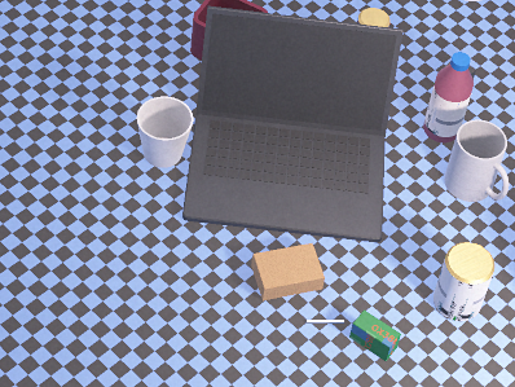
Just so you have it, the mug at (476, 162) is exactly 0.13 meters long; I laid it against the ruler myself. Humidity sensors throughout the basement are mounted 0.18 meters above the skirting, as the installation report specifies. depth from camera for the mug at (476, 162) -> 2.45 meters
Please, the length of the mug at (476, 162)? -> 0.13 meters
